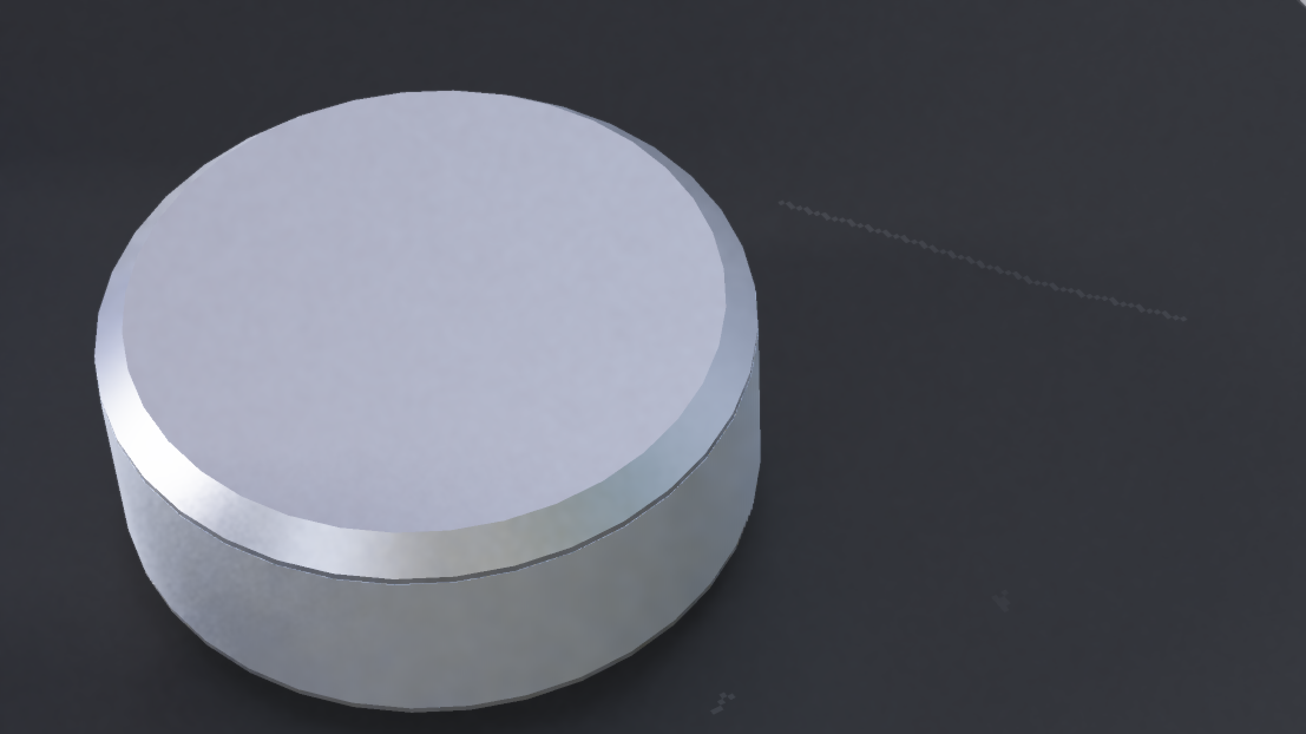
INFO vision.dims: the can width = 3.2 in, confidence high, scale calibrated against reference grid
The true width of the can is 3.2 in.
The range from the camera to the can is 18.2 in.
